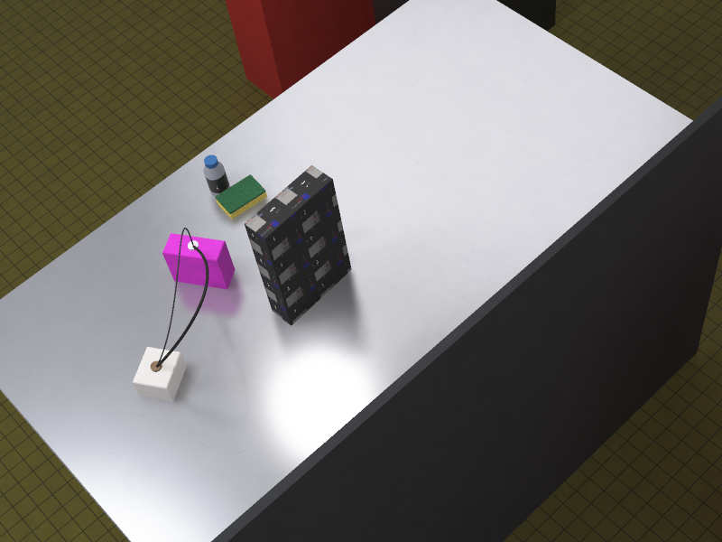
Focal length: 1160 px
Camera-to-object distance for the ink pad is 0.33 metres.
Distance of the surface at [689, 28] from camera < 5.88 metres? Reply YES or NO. YES
